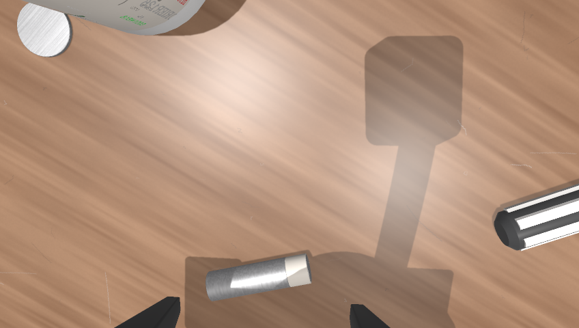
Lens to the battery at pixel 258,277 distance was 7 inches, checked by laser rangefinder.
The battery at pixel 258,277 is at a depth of 7 inches.
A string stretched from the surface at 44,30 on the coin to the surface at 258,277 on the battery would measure 6 inches.
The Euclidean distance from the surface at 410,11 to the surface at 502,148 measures 3 inches.
